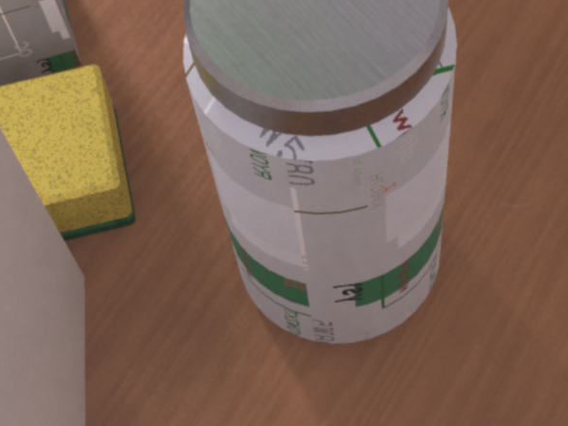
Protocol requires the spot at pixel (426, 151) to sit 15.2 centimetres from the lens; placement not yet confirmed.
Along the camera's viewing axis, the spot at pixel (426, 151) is 30.6 centimetres out.
